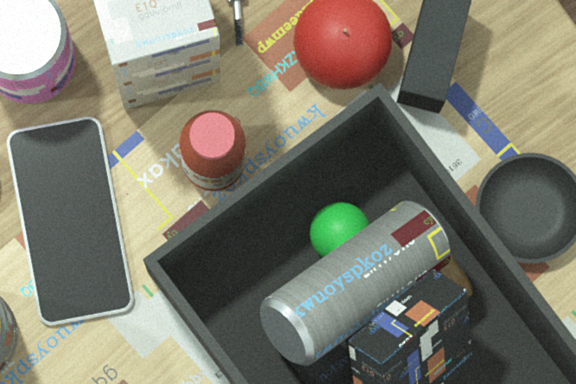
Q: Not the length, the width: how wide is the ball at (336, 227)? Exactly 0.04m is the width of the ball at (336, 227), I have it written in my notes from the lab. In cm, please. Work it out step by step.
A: Real size = 4.0 cm (as stated)
Answer: 4.0 cm
